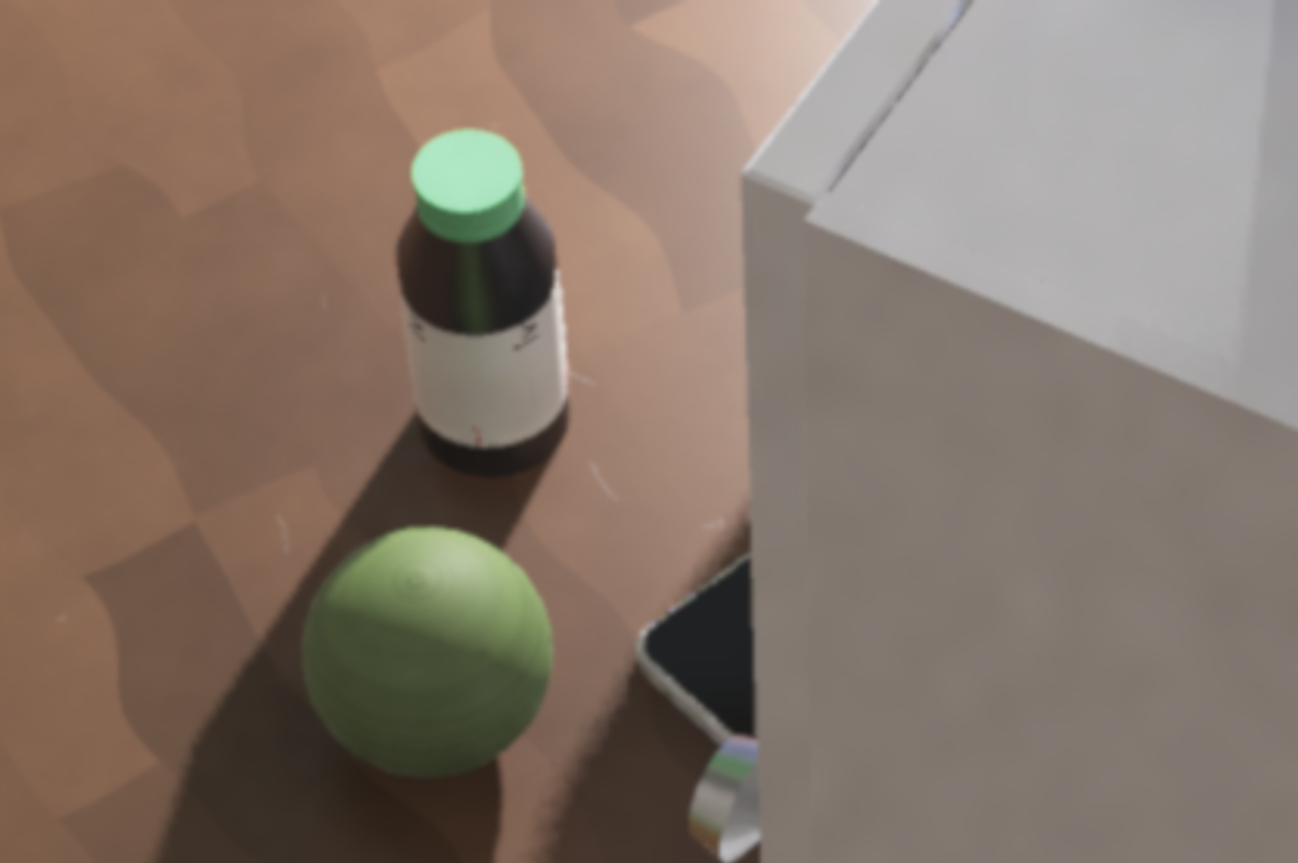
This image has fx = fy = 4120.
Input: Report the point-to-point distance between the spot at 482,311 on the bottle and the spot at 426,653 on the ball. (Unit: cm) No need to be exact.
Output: ~11 cm
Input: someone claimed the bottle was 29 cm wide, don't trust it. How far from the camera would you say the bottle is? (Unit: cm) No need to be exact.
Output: Its depth is about 117 cm.
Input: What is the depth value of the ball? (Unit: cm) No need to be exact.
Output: About 111 cm from the camera.
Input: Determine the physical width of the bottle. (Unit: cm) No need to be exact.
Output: Approximately 4 cm.
